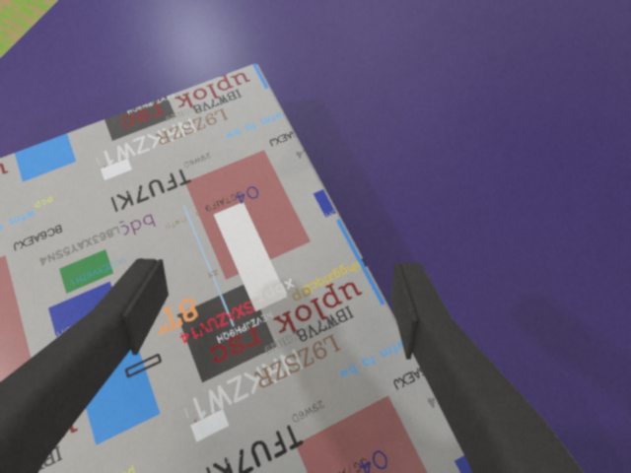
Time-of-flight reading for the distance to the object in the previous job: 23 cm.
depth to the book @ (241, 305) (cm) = 16
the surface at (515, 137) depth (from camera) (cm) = 22.3
